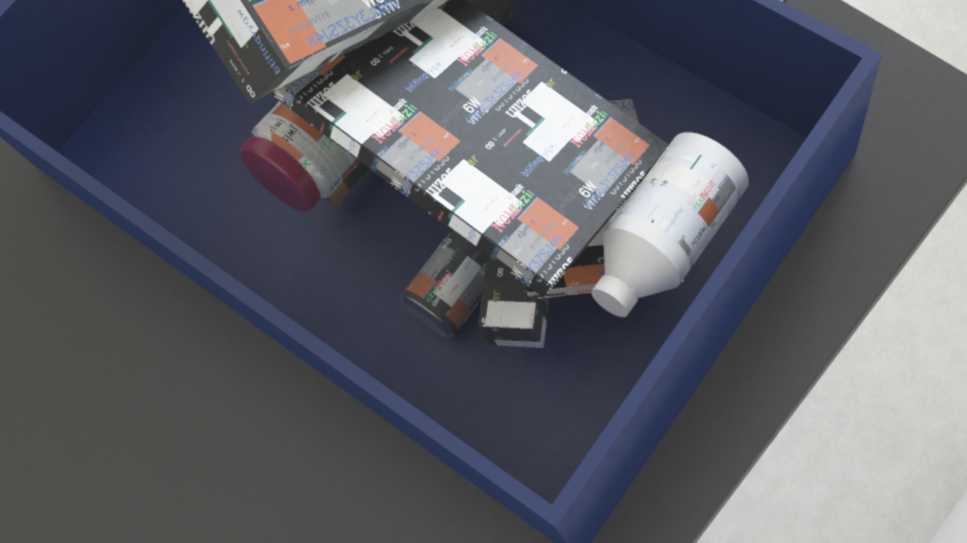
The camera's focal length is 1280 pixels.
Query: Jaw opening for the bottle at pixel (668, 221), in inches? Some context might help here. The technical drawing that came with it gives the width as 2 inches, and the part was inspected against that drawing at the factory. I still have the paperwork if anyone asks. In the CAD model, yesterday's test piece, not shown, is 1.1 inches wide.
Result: 2 inches.
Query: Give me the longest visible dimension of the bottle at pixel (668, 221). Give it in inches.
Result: 4.6 inches.
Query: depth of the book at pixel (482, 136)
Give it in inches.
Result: 28.5 inches.
